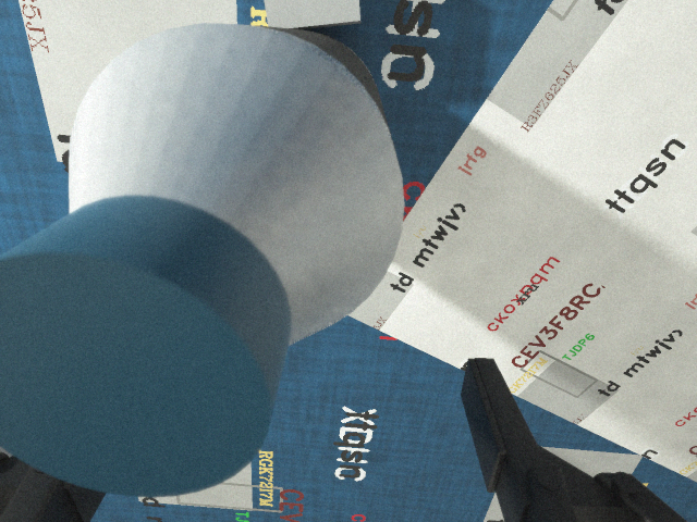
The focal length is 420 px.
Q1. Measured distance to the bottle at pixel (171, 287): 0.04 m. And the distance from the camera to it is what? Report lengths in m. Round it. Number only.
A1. 0.04

